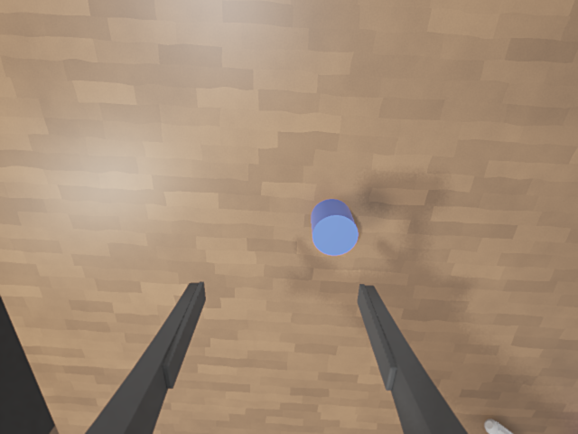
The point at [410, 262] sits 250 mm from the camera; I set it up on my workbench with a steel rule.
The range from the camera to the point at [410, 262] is 250 mm.
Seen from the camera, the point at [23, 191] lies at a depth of 235 mm.
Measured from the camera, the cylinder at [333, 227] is 205 mm away.
